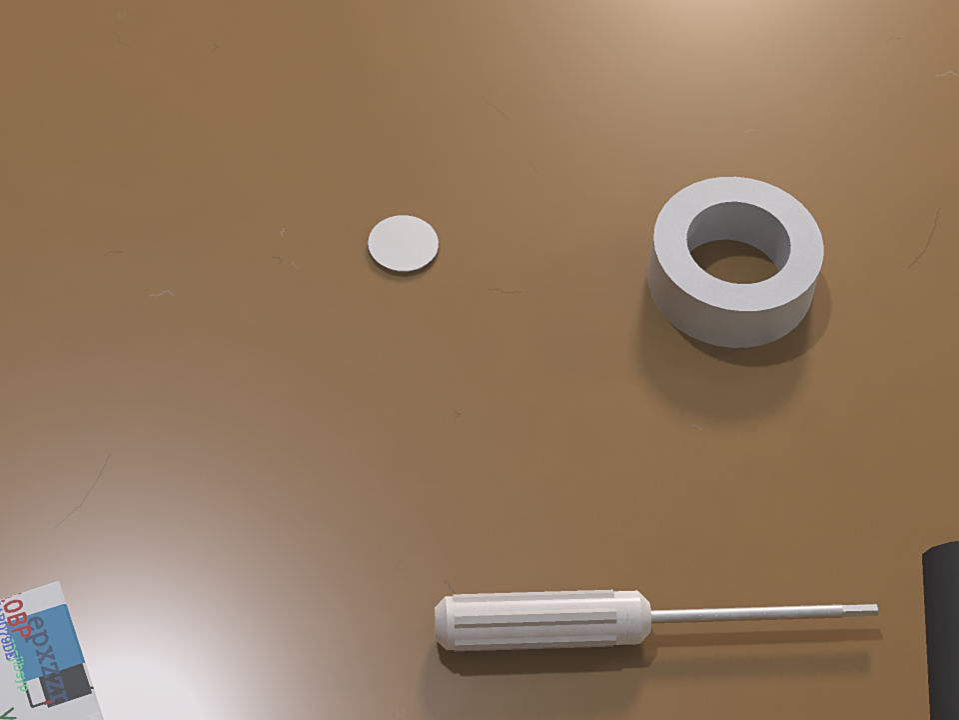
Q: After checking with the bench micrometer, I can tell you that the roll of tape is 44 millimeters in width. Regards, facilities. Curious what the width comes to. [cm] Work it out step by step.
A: Physical size ~ 4.4 cm (given)
There's nothing to calculate: the width is 4.4 cm.
